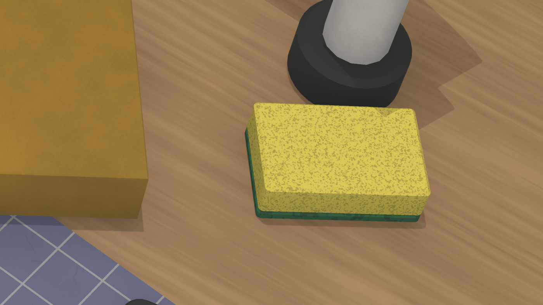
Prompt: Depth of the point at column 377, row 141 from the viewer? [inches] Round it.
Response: 48in

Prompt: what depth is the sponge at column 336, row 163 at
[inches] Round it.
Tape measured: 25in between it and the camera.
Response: 25in

